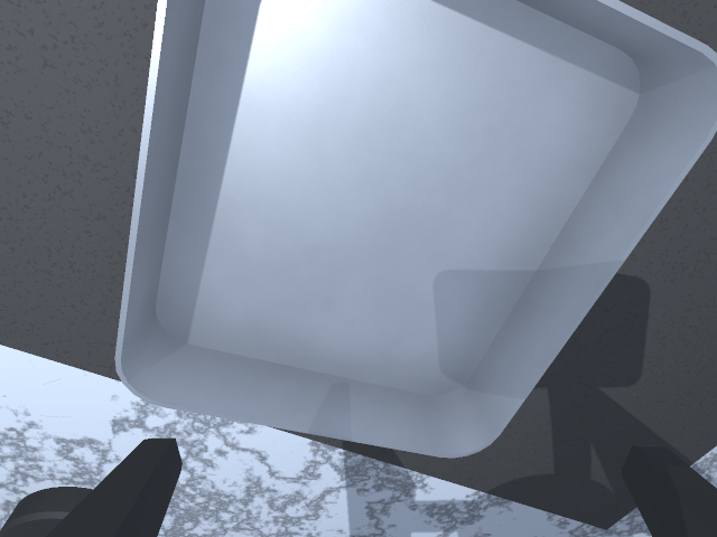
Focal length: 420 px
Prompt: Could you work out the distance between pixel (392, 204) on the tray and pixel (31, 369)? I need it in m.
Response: 0.232 metres

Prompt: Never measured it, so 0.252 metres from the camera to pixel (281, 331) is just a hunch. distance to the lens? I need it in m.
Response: 0.245 metres

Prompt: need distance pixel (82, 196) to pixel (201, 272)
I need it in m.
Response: 0.065 metres

